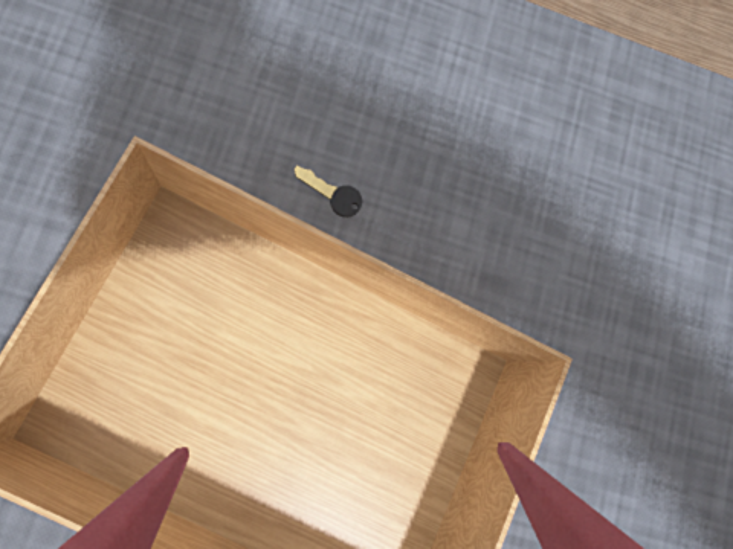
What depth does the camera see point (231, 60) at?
About 12.2 in.
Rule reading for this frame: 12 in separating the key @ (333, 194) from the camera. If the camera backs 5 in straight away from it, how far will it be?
17 in.
